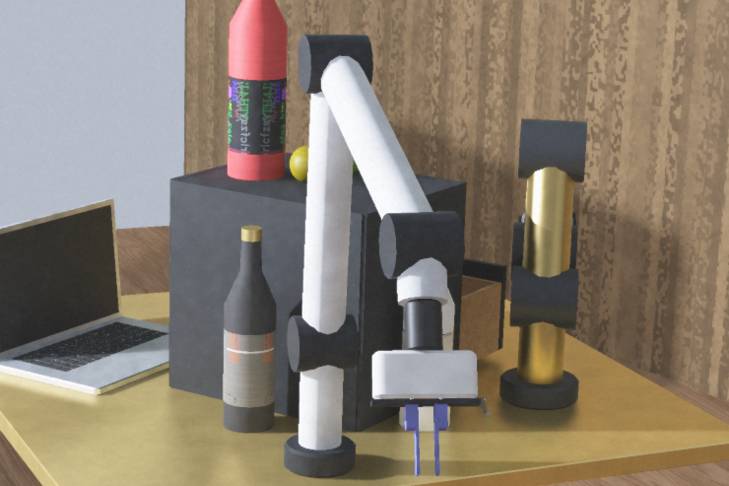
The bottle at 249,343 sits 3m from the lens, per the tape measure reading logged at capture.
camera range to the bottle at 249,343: 3m
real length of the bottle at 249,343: 0.32m
